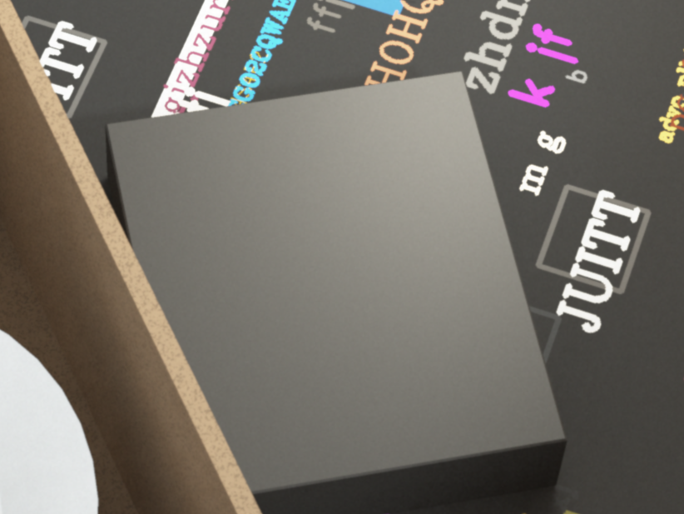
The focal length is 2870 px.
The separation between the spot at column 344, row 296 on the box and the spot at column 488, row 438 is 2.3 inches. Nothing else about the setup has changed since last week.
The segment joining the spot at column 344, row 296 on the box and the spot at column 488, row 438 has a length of 2.3 inches.
